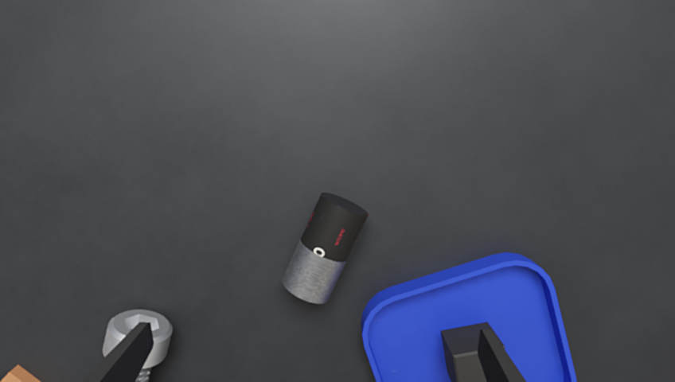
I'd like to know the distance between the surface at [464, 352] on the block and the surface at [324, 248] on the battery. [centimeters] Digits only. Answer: 8.8
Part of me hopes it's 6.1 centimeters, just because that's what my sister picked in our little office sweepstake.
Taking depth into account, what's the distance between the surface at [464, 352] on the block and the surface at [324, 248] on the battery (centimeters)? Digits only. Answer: 8.8
